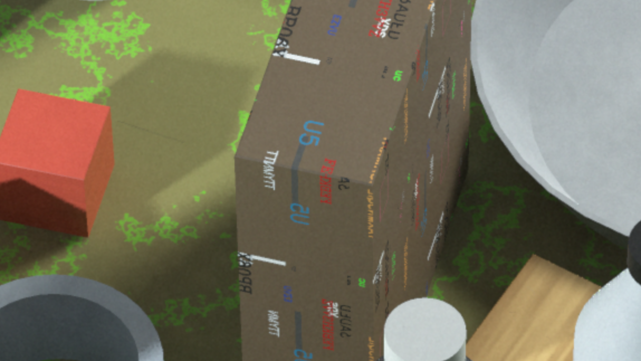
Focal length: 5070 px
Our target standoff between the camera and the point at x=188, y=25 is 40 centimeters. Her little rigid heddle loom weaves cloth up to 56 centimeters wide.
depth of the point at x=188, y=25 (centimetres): 235
